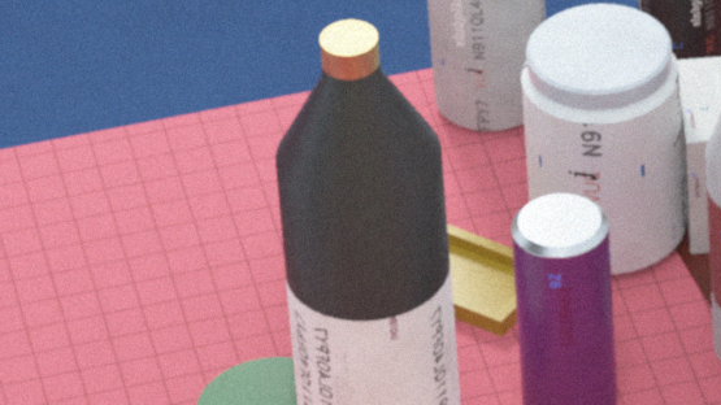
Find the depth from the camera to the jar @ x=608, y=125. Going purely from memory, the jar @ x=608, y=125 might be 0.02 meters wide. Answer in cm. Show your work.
True size: about 8.7 cm
Opposite edges: (526, 143), (680, 135)
Size in pixels = sqrt((680 - 526)^2 + (143 - 135)^2) = 154 px
Focal length: about 6550 px
Distance from the camera = focal length * true size / size in pixels = 6550 * 8.7 / 154 = 370.0 cm
